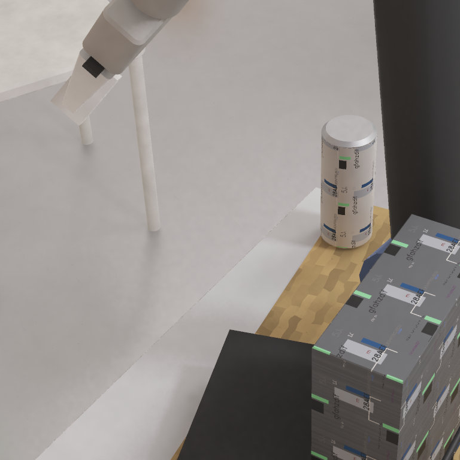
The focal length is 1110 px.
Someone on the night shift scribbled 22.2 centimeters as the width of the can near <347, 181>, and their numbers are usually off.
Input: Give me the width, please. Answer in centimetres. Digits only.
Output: 5.2
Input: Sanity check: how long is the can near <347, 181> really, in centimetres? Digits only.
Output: 13.9
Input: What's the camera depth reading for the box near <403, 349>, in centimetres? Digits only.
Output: 72.5
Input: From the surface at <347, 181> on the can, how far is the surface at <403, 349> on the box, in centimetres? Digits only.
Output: 36.5
